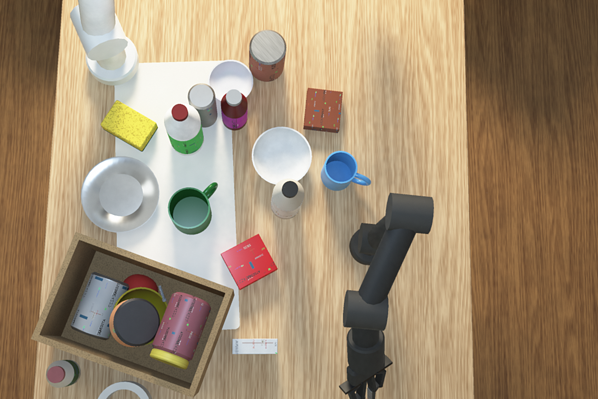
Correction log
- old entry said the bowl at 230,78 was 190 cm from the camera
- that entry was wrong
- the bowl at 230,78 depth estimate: 166 cm
